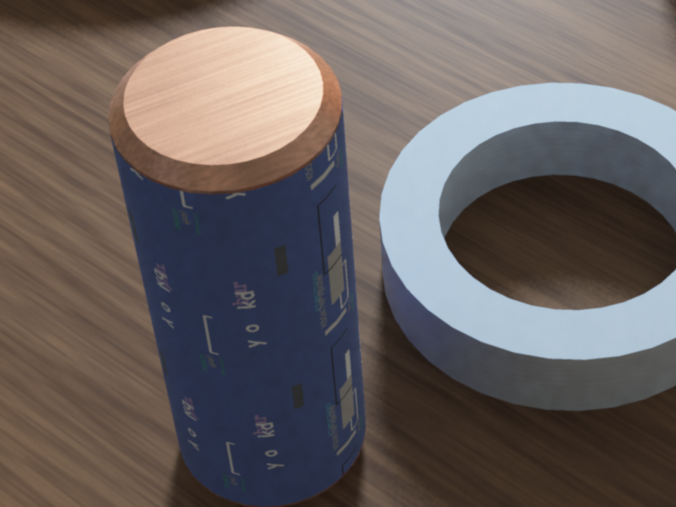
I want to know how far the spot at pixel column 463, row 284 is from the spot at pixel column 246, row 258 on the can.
4.5 inches
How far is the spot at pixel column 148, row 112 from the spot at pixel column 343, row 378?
3.8 inches
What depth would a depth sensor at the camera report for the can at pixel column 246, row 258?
14.9 inches
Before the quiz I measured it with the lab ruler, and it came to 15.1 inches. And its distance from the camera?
15.1 inches
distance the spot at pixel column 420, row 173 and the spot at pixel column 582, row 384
3.4 inches
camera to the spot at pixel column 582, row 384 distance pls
18.6 inches
